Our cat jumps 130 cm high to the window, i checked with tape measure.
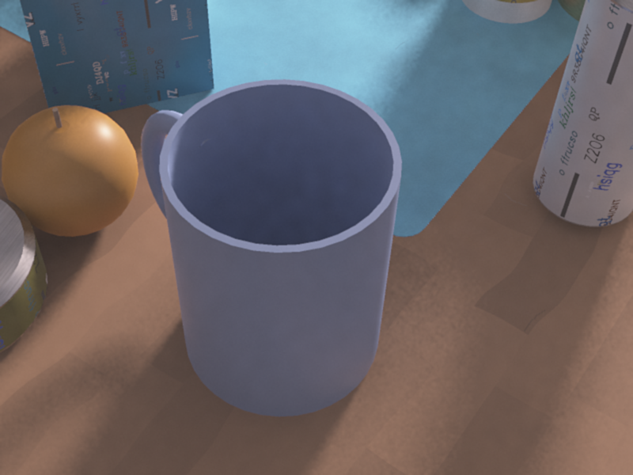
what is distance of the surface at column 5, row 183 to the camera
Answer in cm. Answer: 42.3 cm
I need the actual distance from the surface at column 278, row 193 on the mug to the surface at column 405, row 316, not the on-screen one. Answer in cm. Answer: 8.3 cm
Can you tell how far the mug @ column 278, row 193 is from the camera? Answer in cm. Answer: 40.9 cm
